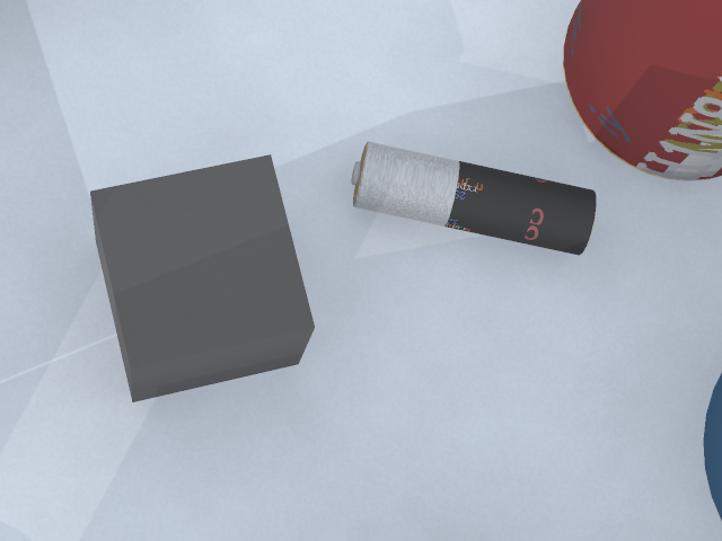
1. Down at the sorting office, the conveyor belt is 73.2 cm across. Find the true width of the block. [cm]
The block: about 3.6 cm.
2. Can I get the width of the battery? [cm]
The battery: about 1.4 cm.
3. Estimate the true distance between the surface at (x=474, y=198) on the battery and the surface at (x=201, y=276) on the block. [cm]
Roughly 6.5 cm in a straight line.
